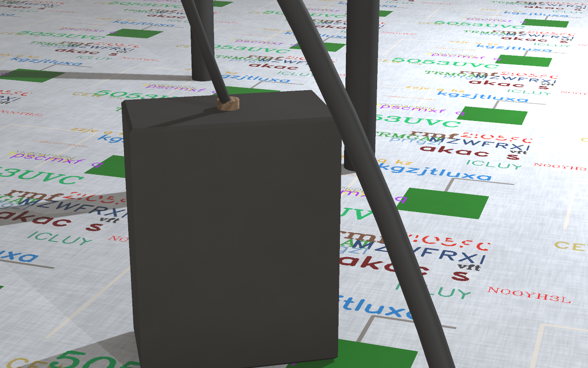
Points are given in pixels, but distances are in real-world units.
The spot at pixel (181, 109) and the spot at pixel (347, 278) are 7.9 in apart.
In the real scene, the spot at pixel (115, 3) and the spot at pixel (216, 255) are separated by 50.9 in, point to point.
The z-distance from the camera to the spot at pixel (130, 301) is 26.6 in.
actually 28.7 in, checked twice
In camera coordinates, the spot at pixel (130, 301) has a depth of 28.7 in.
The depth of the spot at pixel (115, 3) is 75.7 in.
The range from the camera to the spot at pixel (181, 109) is 24.1 in.
